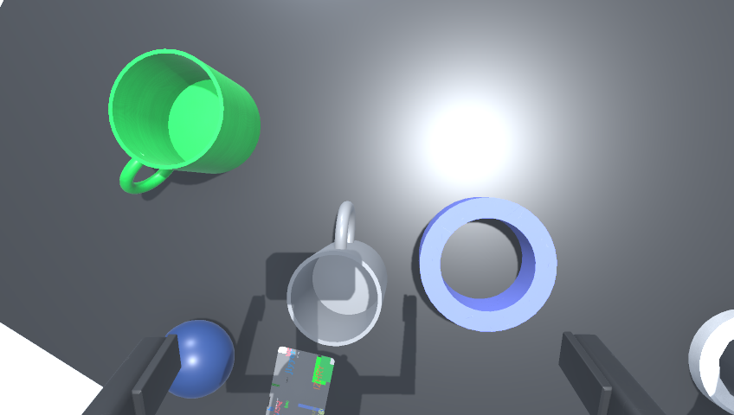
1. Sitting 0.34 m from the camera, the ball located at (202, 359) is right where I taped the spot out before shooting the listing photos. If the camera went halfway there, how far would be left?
That would be 0.17 m.
